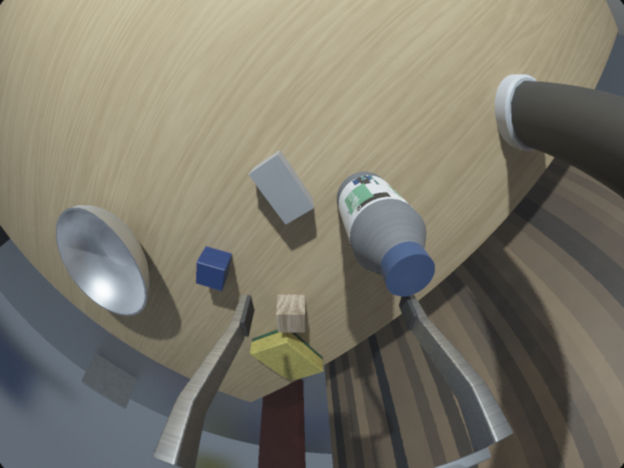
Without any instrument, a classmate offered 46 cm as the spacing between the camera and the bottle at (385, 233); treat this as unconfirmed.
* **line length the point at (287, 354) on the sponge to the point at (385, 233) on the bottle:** 25 cm
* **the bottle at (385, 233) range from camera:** 14 cm
